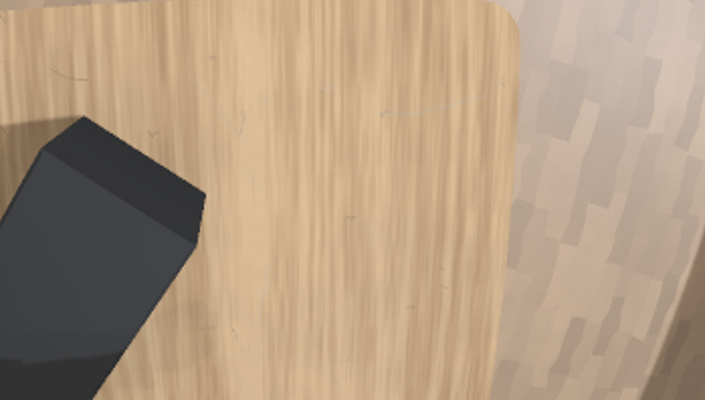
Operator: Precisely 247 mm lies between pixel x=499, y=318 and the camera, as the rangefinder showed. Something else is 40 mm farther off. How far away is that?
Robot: Going by the figure you gave, it's 287 mm.
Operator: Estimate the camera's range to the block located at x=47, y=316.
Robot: The camera is separated from the block located at x=47, y=316 by 169 mm.
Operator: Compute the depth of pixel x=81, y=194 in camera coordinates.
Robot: The depth of pixel x=81, y=194 is 162 mm.
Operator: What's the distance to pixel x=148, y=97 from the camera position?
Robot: The z-distance from the camera to pixel x=148, y=97 is 208 mm.
